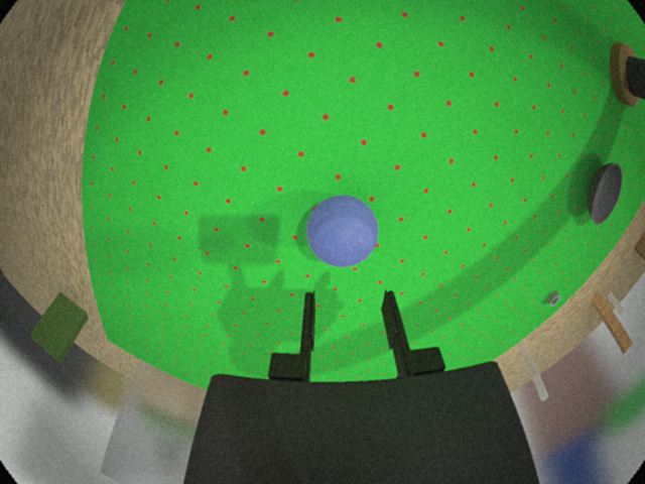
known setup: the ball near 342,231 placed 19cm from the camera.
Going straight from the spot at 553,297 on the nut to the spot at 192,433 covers 153.2cm.
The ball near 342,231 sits 19cm from the camera.
